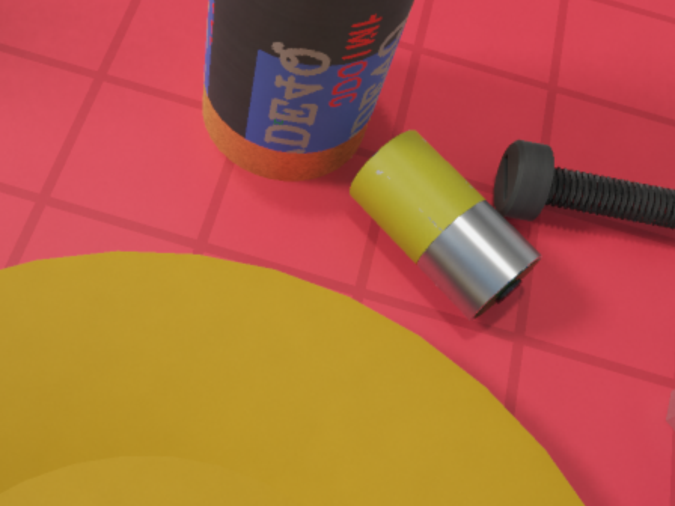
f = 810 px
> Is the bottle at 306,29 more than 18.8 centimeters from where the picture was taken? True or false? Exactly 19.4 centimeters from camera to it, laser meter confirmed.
True.
